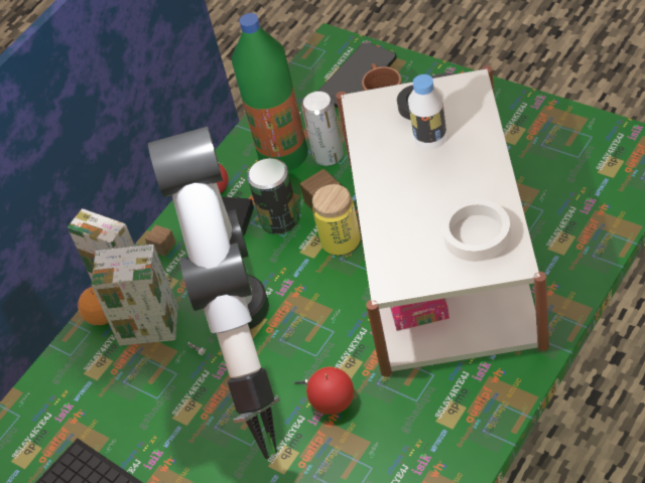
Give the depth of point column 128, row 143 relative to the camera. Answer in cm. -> about 269 cm
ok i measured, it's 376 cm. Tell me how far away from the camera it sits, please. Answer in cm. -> 376 cm
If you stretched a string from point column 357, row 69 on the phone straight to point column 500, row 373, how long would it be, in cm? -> about 99 cm
